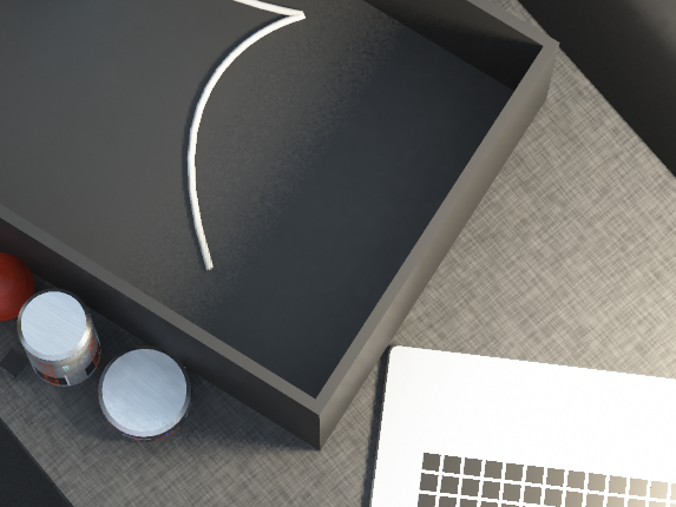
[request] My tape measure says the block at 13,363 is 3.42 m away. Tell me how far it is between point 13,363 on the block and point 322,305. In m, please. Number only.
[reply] 0.36
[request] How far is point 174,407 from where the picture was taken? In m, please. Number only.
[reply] 3.38
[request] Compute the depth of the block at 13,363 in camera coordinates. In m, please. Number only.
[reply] 3.42
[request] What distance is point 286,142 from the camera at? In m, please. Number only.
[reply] 3.49
